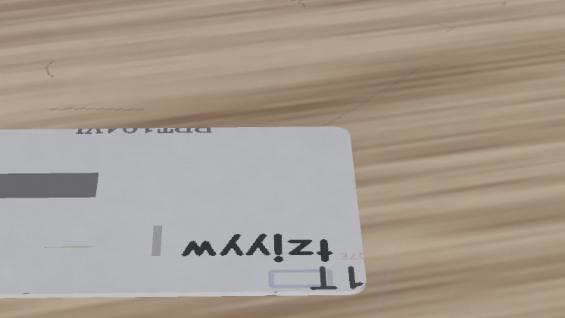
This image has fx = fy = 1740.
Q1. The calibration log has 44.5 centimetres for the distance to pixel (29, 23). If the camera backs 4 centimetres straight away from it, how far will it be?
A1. 48.5 centimetres

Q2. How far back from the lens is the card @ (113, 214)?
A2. 36.6 centimetres

